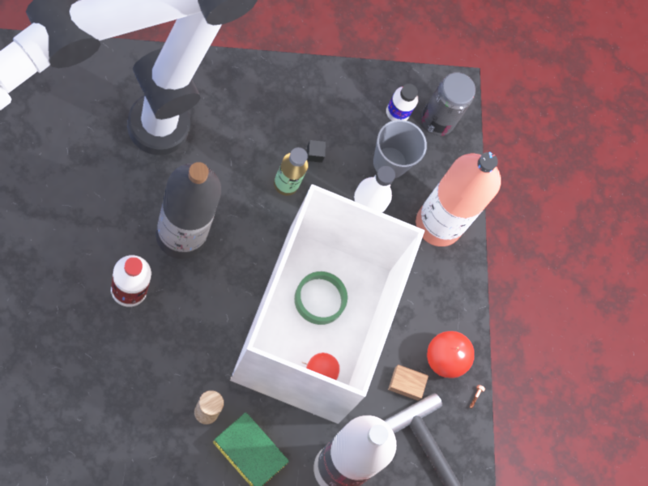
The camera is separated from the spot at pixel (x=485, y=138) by 3.54 m.
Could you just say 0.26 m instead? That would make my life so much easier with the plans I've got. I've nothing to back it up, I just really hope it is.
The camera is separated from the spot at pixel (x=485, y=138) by 3.54 m.
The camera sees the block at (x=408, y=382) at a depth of 2.48 m.
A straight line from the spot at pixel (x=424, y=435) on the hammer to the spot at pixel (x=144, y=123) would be 0.73 m long.
